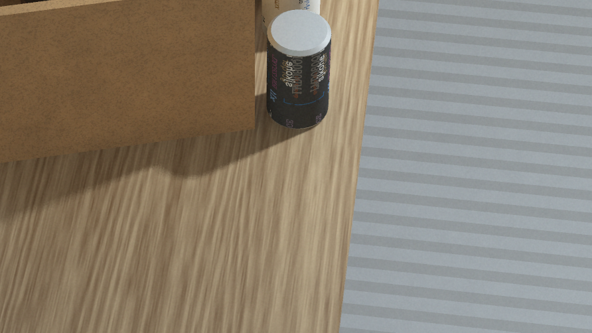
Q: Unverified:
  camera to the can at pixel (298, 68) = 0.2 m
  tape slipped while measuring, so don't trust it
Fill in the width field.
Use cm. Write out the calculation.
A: Distance from the camera: about 210.5 cm
Edge pixels: (267, 69), (329, 69)
Span in the image = 329 - 267 = 62 px
Focal length: about 2040 px
Real span = distance from the camera * span in the image / focal length = 210.5 * 62 / 2040 = 6.4 cm
